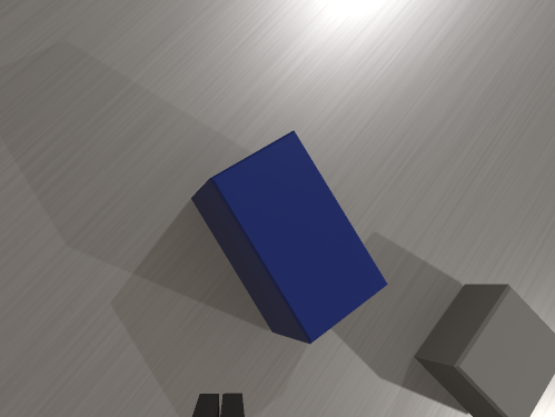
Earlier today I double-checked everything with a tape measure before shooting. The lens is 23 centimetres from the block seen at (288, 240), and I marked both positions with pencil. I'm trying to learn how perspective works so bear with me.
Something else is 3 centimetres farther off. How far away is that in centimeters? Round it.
It works out to 26 centimetres.
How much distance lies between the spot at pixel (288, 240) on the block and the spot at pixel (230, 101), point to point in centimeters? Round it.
I get 11 centimetres.
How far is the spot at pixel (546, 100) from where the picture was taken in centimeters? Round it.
The camera is 37 centimetres from the spot at pixel (546, 100).
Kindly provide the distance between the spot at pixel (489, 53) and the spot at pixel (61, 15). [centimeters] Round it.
29 centimetres
